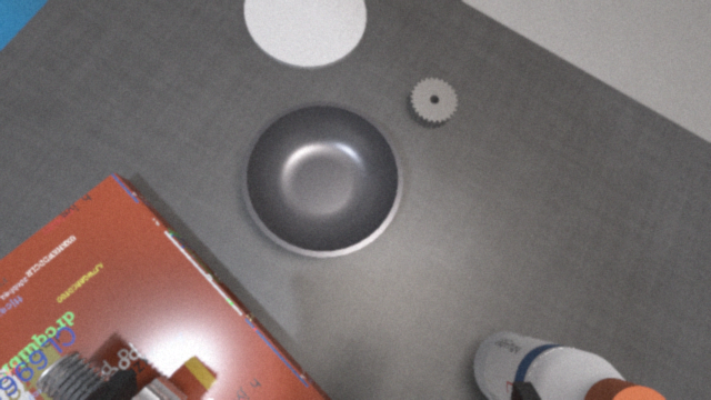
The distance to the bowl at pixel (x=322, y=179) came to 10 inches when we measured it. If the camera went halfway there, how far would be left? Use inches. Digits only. 5
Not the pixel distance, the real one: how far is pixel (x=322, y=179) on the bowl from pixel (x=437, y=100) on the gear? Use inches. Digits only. 4
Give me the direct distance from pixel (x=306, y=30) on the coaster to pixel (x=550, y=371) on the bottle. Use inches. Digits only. 10
